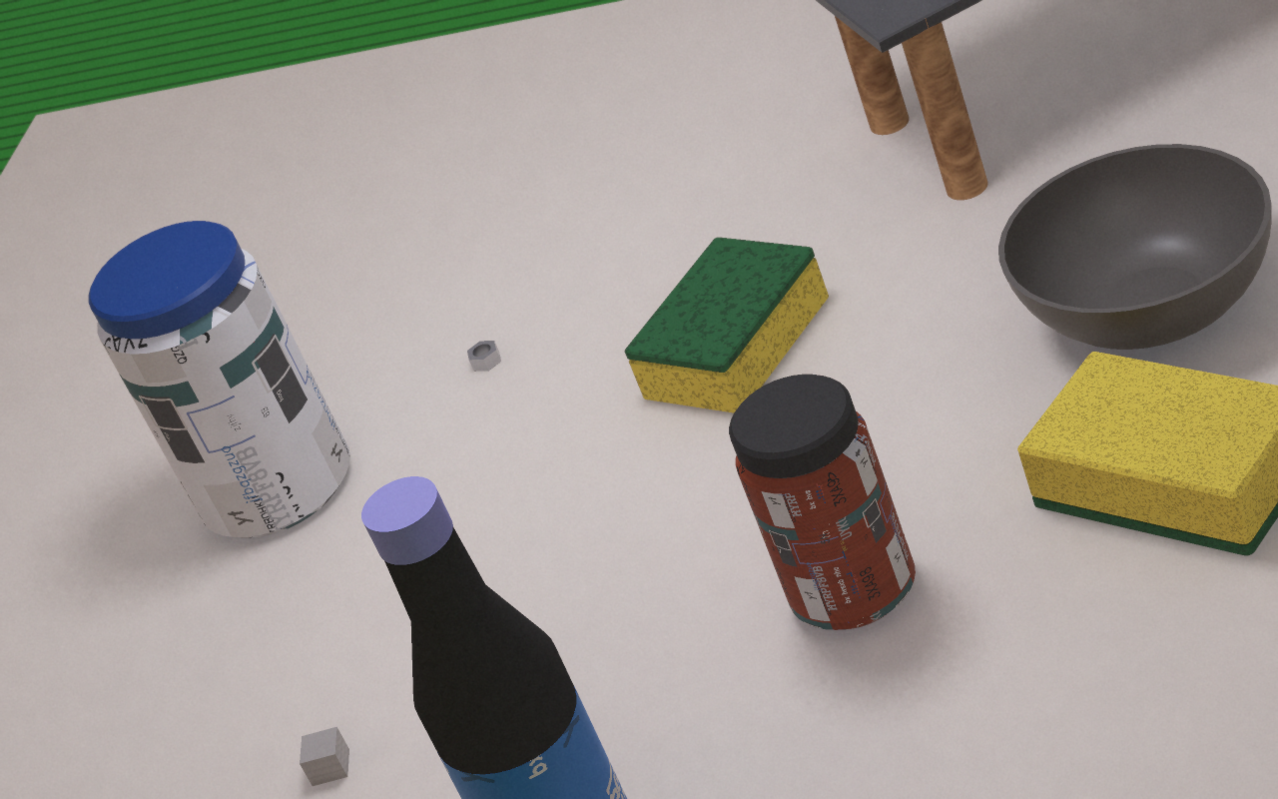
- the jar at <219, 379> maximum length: 169 mm
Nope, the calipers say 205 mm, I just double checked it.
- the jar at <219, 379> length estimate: 205 mm
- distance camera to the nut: 1743 mm
